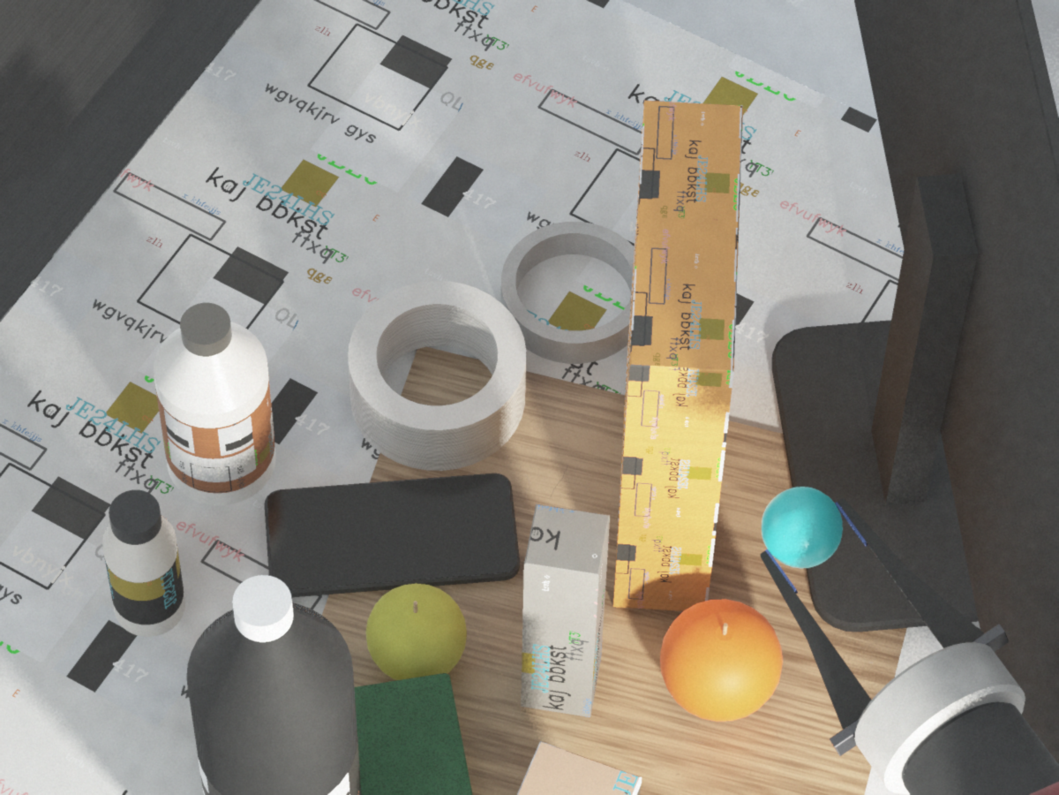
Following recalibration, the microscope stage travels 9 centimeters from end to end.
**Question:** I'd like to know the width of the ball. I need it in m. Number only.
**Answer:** 0.04

